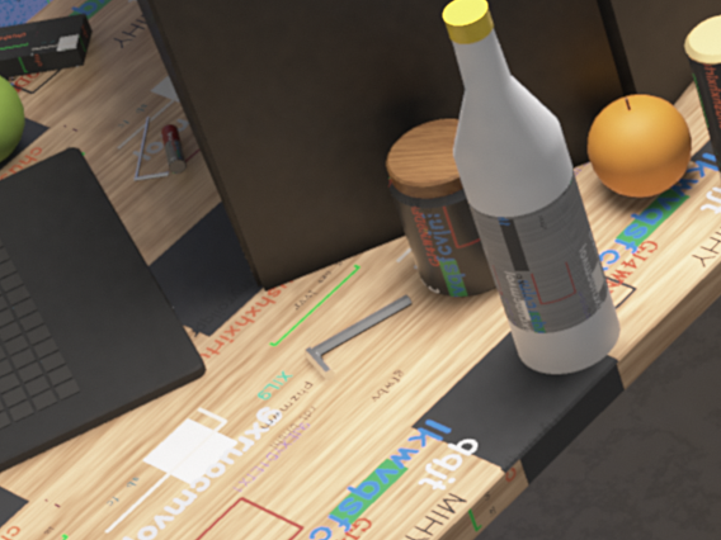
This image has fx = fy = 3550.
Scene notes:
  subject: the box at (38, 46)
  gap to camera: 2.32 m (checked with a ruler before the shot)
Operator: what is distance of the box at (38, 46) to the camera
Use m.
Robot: I'll go with the given 2.32 m.
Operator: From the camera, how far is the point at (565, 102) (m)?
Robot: It's 2.07 m away.
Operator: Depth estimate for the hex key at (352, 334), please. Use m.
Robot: 2.03 m from the camera.
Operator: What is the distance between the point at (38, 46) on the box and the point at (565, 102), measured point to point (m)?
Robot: Straight line: 0.42 m.
